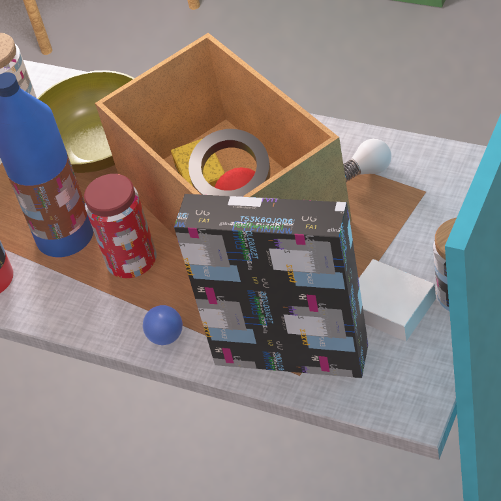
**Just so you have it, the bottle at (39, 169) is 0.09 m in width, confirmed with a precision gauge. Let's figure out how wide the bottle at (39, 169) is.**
0.09 m

